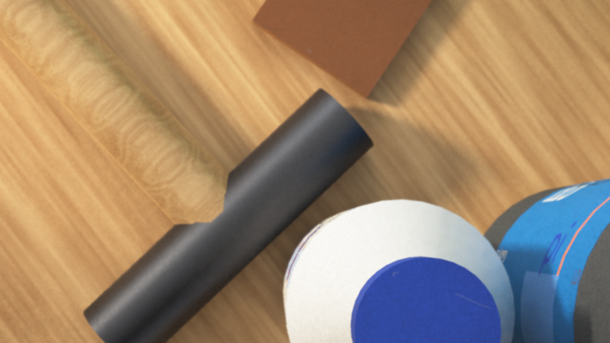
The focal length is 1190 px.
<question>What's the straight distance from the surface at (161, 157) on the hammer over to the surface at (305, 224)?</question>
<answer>0.059 metres or so.</answer>
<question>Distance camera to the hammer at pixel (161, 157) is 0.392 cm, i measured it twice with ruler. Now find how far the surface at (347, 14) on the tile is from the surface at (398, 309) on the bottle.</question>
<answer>That's roughly 0.191 metres.</answer>
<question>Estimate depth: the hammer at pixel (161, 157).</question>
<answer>0.392 cm can't be right. It looks like about 0.392 metres.</answer>
